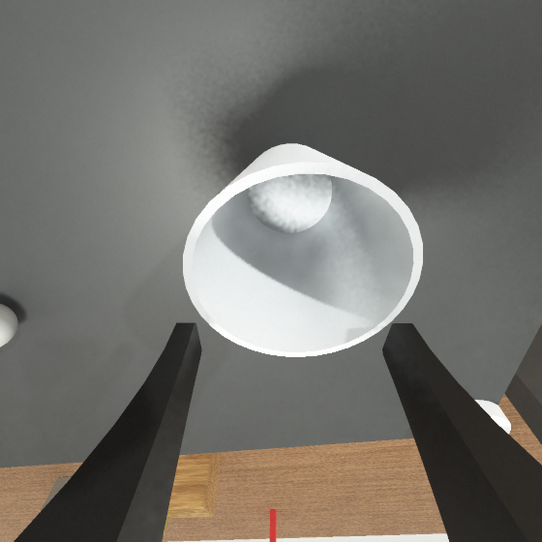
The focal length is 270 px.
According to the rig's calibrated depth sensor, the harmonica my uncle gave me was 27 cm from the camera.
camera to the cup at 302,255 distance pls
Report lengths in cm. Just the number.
16.4
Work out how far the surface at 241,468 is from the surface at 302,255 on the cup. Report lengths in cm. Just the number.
249.9
